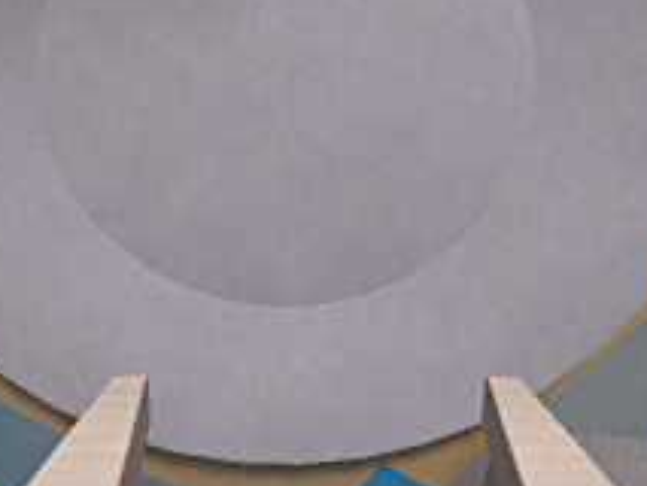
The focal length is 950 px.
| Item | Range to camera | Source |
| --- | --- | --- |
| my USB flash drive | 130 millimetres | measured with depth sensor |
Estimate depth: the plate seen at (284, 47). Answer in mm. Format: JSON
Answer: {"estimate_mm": 265}
